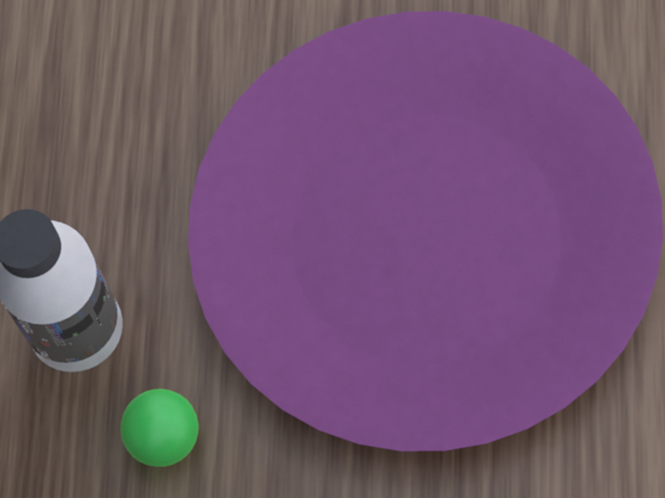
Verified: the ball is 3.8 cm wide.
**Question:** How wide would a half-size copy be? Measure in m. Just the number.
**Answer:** 0.019

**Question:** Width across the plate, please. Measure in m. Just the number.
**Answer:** 0.243

